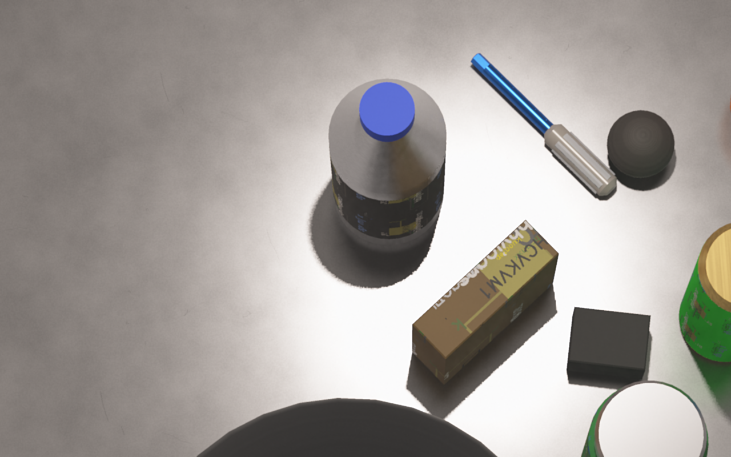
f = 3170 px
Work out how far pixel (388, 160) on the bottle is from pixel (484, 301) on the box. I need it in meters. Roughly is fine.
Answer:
0.1 m.
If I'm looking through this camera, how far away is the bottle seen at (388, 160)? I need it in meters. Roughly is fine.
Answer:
1.7 m.
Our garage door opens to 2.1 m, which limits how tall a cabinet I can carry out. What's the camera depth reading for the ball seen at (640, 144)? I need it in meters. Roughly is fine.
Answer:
1.8 m.
